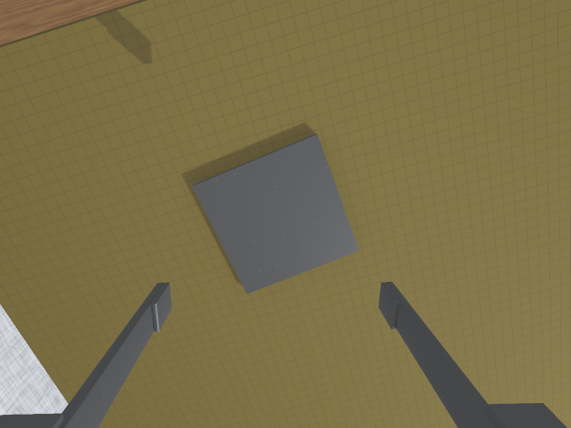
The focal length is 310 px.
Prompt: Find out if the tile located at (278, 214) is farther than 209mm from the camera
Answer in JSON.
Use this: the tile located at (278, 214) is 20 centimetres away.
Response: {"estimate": false}

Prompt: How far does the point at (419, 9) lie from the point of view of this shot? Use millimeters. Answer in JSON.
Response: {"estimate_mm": 176}

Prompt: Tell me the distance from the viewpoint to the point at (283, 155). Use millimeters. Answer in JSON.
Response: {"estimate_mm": 189}

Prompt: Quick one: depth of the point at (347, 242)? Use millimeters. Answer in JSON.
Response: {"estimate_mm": 209}

